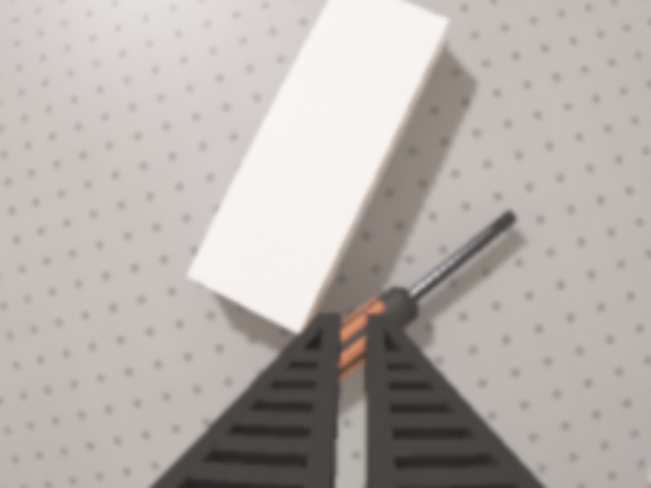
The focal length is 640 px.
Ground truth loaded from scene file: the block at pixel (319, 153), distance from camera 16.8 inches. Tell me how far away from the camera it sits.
16.8 inches
